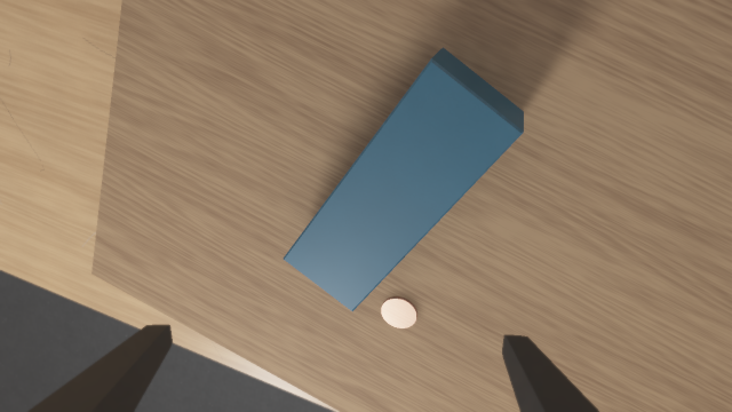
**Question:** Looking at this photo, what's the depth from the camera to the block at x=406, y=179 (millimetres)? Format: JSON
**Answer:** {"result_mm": 187}

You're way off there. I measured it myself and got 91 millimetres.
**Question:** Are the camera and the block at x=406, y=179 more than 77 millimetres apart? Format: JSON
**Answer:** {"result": true}

